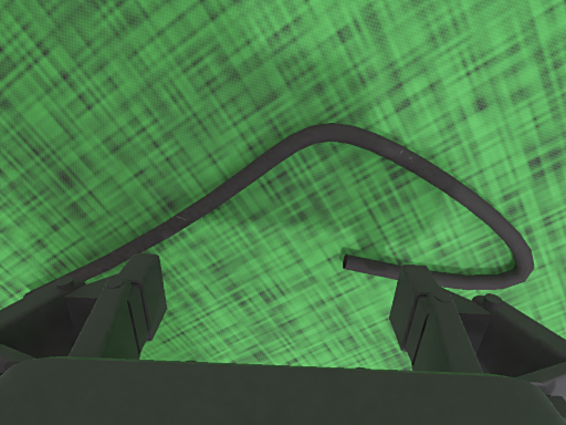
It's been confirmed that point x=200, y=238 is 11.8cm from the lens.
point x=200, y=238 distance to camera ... 11.8cm
